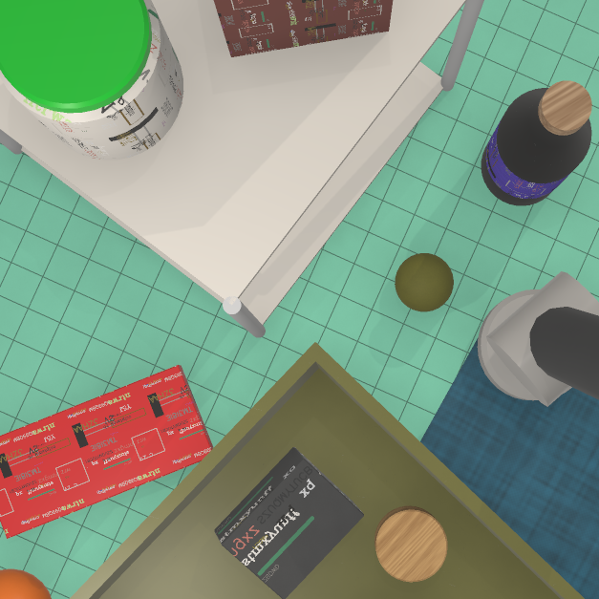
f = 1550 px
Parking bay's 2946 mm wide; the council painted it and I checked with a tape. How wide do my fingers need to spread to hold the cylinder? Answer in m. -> 0.053 m
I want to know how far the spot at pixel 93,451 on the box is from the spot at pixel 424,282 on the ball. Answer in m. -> 0.268 m
